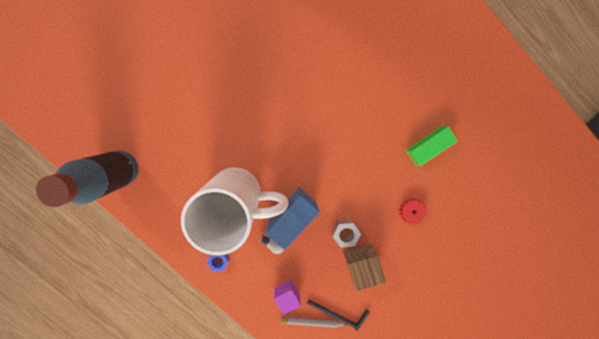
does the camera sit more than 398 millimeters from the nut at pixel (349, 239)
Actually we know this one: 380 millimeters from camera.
no
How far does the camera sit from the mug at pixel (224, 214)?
The depth is 370 millimeters.
